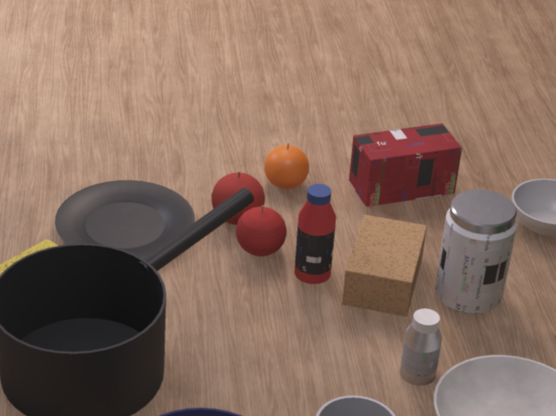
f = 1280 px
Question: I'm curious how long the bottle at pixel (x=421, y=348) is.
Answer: My estimate is 0.09 m.

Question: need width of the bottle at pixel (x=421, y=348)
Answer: I'd put it at 0.04 m.

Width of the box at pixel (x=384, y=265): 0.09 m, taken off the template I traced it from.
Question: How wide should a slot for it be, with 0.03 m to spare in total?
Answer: That would be 0.12 m.

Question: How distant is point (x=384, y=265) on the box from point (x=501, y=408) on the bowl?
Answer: Straight line: 0.25 m.

